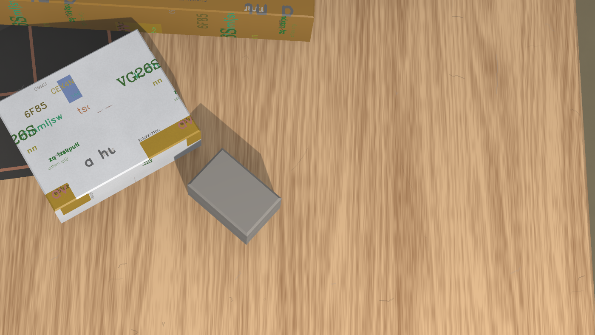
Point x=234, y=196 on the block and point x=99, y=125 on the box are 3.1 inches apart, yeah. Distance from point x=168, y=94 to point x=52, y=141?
about 2.5 inches
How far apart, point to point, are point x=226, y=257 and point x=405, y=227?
about 3.8 inches
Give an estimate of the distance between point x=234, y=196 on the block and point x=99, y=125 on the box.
3.1 inches
